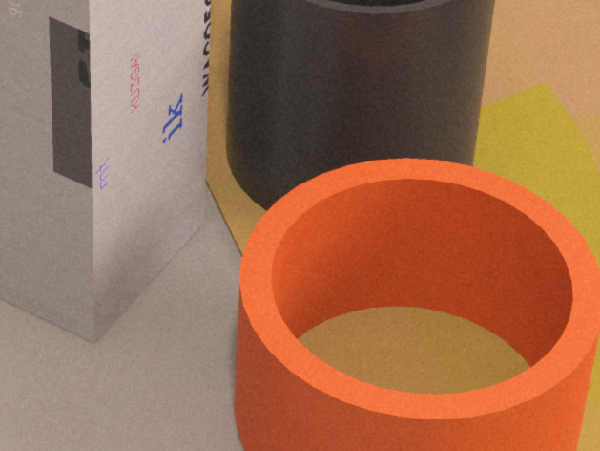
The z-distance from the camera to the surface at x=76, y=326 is 66.1 cm.
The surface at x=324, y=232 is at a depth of 64.5 cm.
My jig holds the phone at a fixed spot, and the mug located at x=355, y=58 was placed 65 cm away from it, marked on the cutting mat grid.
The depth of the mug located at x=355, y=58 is 65 cm.
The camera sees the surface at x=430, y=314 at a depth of 67.5 cm.
